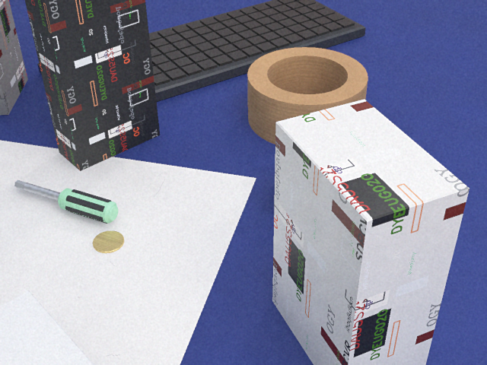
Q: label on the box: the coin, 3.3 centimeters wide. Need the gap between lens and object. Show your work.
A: Real span = 3.3 cm (as stated)
Opposite edges: (93, 241), (123, 241)
Apparent span = 123 - 93 = 30 px
Focal length ≈ 660 px
Depth = focal length * real span / apparent span = 660 * 3.3 / 30 = 72.6 cm
